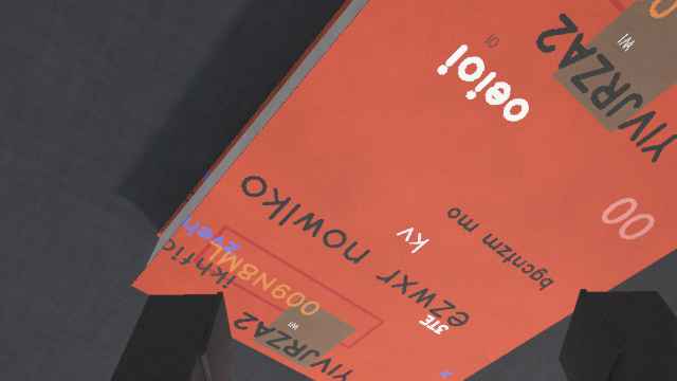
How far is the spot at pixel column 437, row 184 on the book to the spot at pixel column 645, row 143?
6.4 cm
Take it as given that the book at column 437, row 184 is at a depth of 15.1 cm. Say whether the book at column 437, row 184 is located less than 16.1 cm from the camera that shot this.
Yes
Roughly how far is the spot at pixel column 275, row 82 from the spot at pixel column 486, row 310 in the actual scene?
10.9 cm
